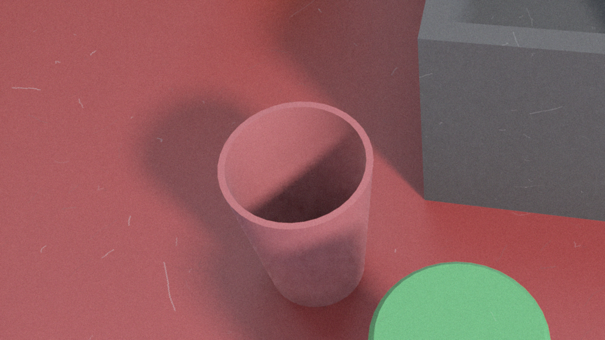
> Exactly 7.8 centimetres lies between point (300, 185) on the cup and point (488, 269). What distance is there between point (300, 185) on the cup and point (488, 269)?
7.8 centimetres
